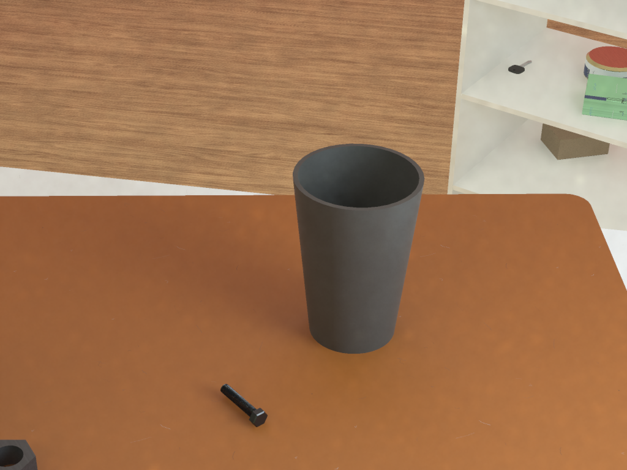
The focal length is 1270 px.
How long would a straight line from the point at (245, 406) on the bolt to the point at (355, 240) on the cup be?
113 mm.
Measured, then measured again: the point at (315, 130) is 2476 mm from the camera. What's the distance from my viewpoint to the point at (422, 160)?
2383 mm.
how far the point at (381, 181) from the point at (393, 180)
9 mm.
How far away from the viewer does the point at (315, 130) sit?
2476 mm.
